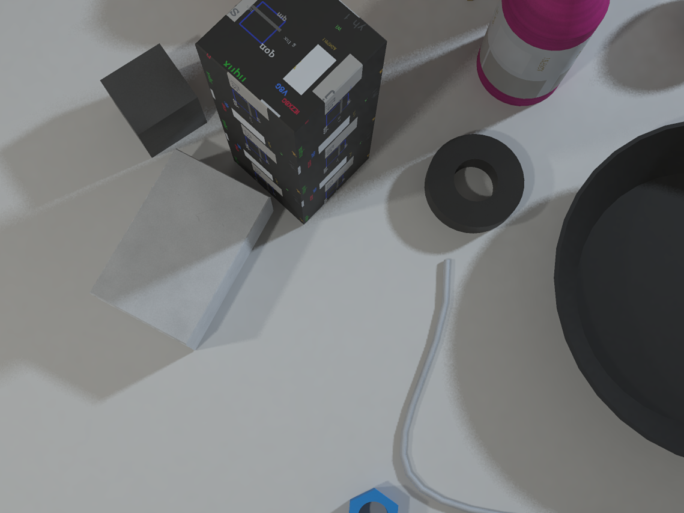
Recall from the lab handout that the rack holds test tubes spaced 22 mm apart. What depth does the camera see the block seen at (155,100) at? Close to 587 mm.
